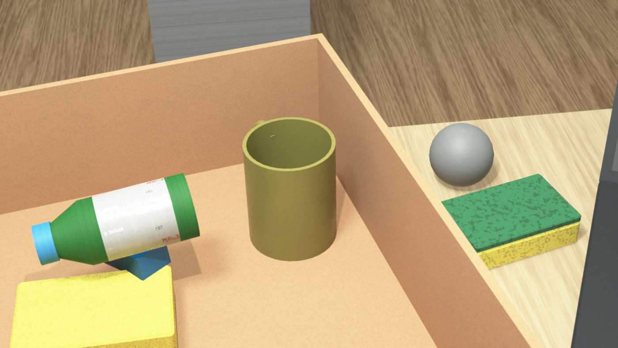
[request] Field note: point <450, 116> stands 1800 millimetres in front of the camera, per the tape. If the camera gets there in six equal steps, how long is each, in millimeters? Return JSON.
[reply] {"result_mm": 300}
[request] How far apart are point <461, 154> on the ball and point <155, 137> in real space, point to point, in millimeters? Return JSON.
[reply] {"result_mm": 228}
